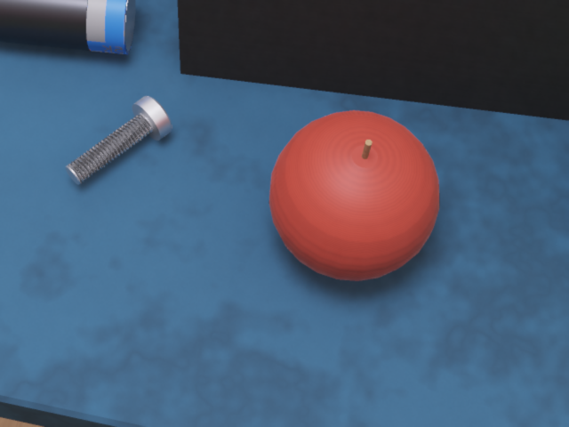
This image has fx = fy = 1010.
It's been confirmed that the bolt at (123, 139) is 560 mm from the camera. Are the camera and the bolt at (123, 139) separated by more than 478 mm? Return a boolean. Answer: true
